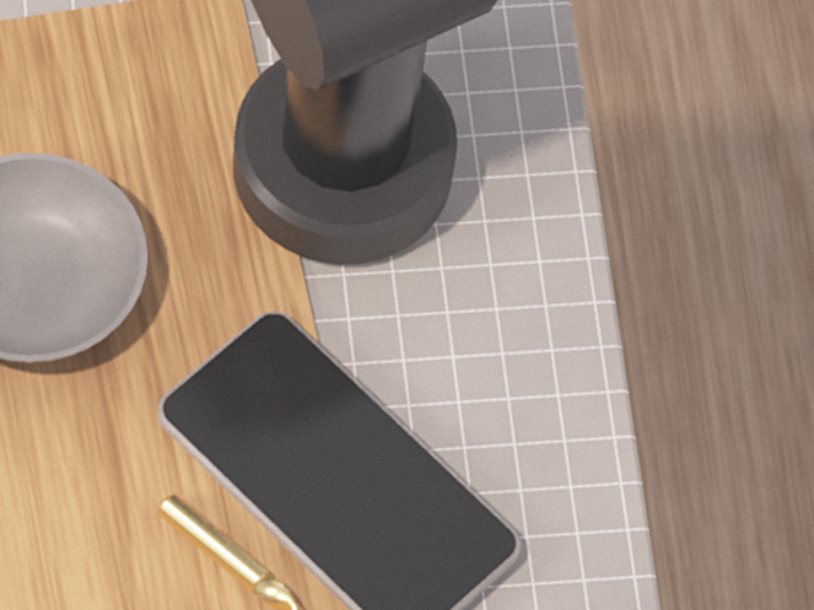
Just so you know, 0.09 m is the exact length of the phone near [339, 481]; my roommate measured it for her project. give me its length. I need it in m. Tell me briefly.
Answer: It's 0.09 m long.
